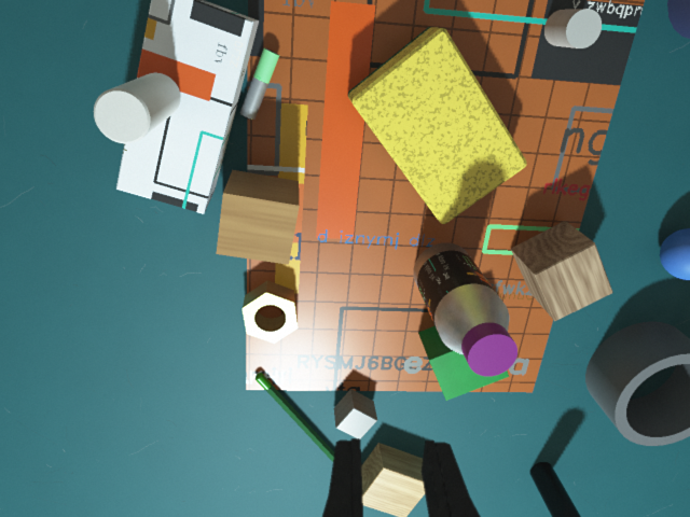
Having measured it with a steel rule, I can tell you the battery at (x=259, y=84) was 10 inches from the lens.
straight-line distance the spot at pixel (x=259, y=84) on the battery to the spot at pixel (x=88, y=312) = 7 inches.
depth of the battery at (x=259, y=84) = 10 inches.
